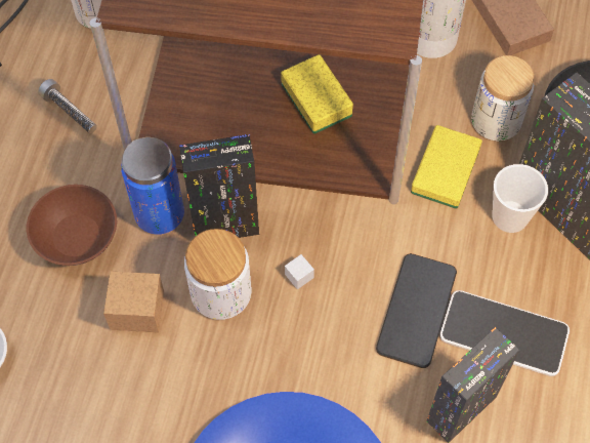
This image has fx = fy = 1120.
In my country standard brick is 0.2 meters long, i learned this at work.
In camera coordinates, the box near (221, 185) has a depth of 1.3 meters.
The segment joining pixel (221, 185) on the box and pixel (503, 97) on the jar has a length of 0.4 meters.
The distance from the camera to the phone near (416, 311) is 1.4 meters.
